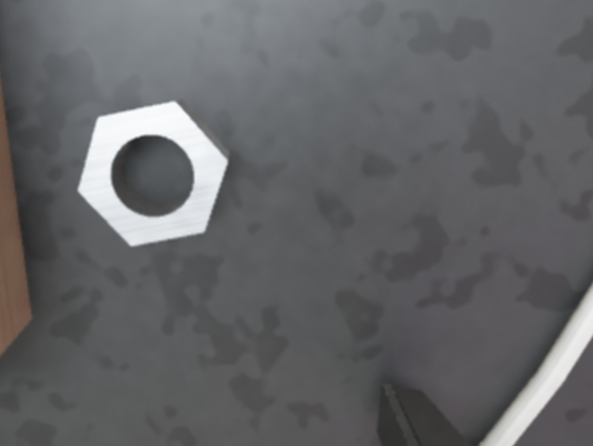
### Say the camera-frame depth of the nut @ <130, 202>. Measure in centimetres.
8.3

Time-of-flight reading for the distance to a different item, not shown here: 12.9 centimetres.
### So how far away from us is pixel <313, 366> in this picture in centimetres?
10.1

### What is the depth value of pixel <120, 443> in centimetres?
10.1

